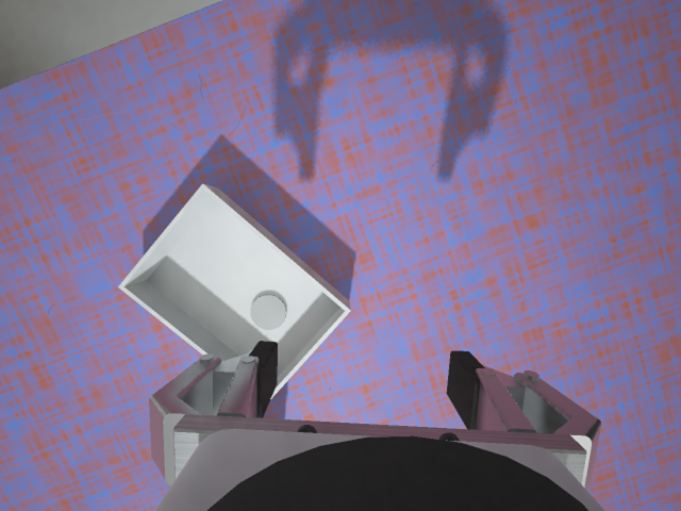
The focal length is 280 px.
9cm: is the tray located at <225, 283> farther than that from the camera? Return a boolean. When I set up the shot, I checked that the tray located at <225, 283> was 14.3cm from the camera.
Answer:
true
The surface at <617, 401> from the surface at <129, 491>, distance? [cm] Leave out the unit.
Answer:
27.9
